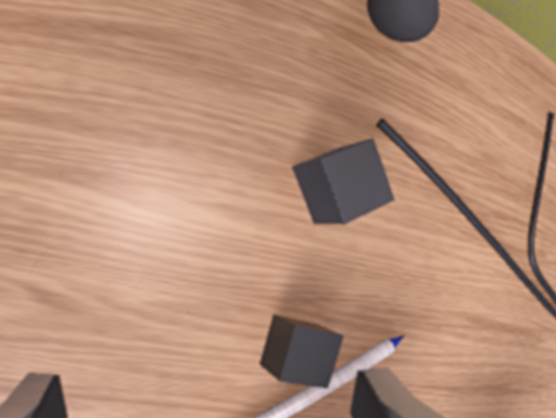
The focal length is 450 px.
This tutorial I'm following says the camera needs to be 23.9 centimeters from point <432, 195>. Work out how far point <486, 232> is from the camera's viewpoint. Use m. I'd estimate 0.261 m.
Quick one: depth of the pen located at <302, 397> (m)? 0.207 m from the camera.
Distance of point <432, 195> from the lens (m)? That's 0.25 m.
